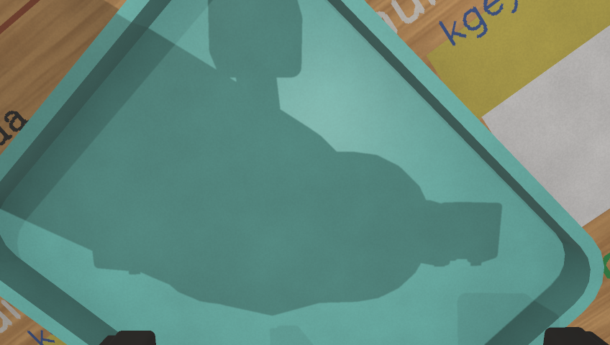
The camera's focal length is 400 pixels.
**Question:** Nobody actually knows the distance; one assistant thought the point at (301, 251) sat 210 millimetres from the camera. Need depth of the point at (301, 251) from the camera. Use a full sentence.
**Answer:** Measured from the camera, the point at (301, 251) is 171 millimetres away.

